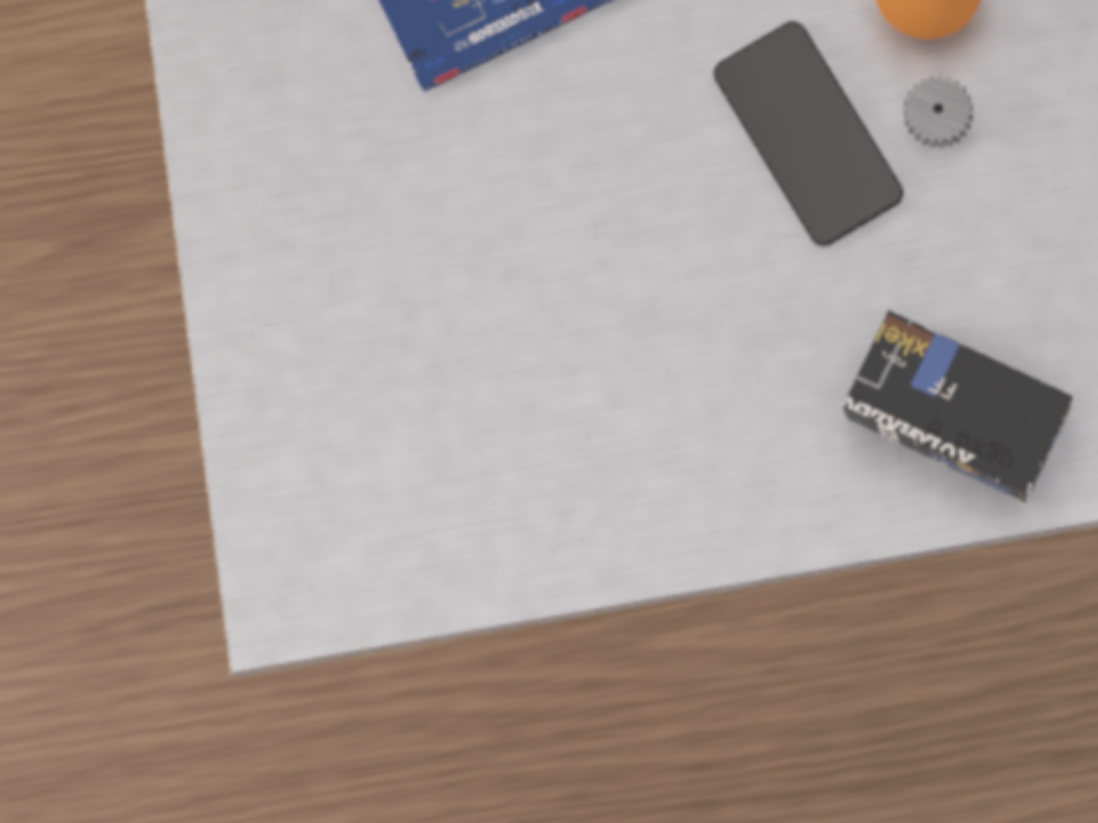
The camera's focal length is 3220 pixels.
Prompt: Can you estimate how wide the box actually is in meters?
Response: 0.07

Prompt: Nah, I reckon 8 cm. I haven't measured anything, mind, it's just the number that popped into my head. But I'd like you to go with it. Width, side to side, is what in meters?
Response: 0.07

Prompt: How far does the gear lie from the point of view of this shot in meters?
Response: 2.13

